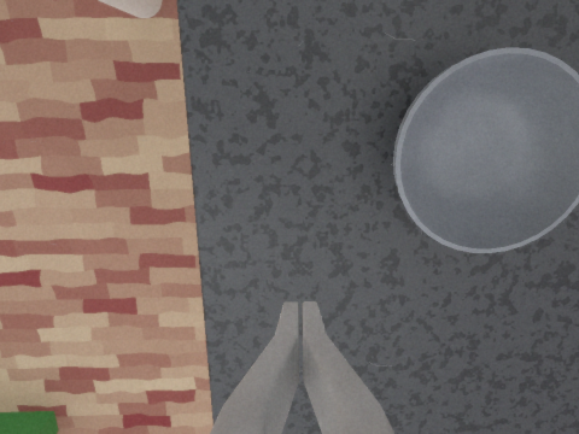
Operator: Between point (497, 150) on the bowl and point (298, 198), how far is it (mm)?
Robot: 146
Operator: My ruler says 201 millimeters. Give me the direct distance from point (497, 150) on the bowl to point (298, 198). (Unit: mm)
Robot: 201
